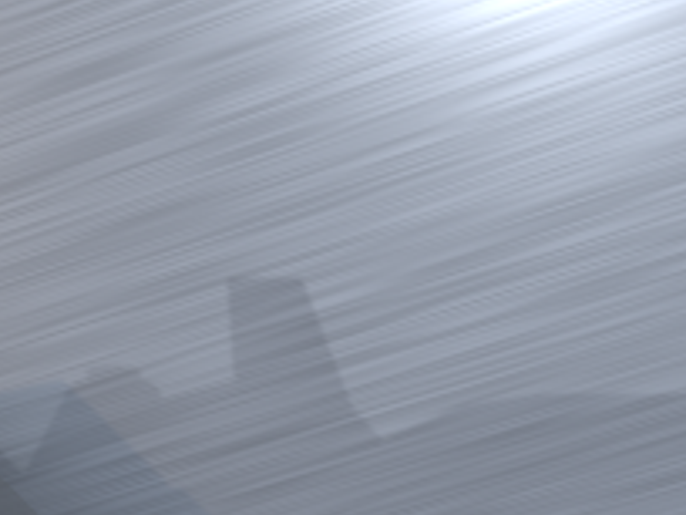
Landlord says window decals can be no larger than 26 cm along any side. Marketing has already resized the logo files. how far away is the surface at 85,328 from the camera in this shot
approx. 16.2 cm
